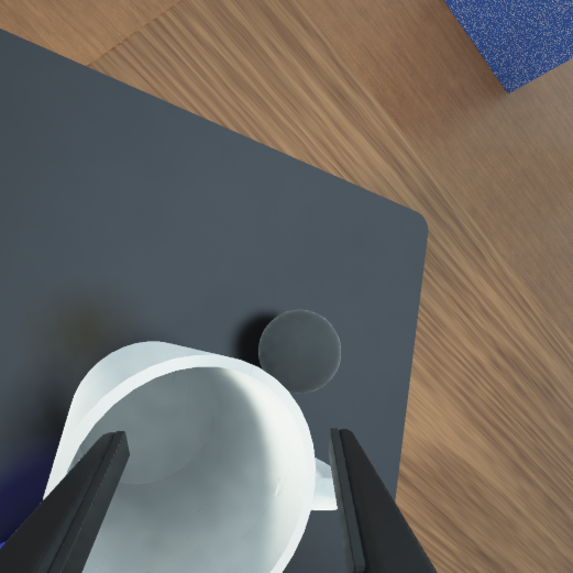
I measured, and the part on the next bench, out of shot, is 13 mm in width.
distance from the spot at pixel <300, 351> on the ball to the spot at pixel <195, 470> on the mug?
roughly 73 mm

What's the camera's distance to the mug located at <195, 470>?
roughly 182 mm

